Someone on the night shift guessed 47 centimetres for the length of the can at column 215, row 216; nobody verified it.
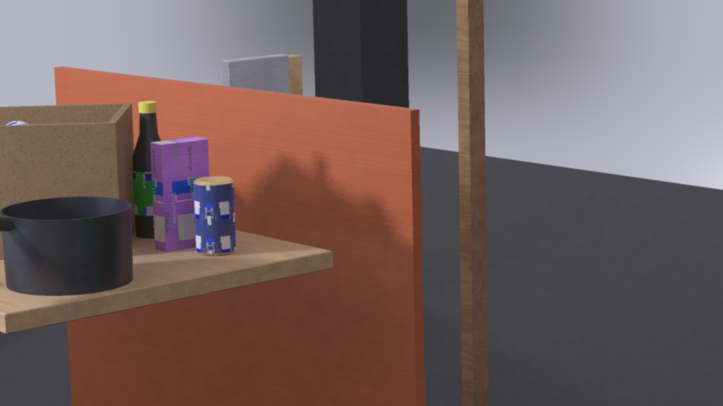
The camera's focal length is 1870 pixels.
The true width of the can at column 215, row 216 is 6 centimetres.
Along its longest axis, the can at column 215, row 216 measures 13 centimetres.
